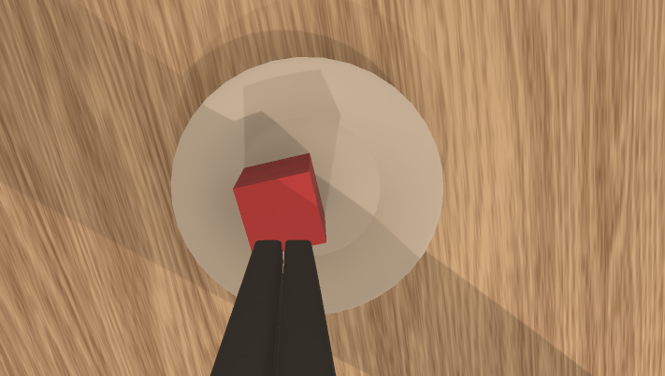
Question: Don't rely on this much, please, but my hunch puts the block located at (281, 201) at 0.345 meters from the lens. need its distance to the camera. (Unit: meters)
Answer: 0.249 meters.

